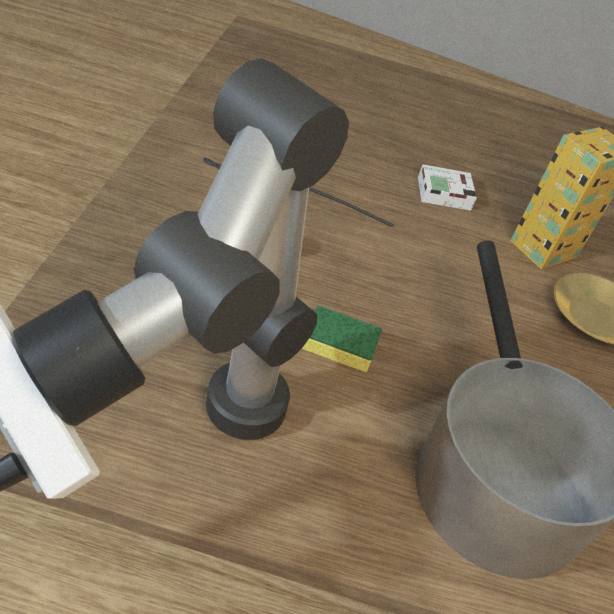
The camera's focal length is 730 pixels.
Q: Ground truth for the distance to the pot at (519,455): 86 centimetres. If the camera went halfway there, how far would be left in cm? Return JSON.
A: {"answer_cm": 43}
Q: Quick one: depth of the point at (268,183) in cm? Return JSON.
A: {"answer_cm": 51.4}
